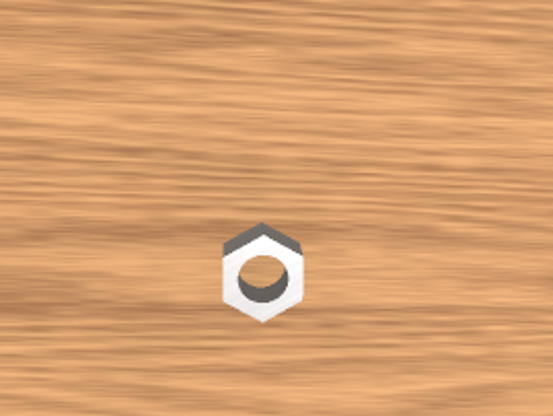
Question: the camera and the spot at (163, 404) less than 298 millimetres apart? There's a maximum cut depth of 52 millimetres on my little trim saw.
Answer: yep

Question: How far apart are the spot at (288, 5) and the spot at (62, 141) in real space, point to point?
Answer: ~63 millimetres

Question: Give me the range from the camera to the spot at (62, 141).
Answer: ~224 millimetres

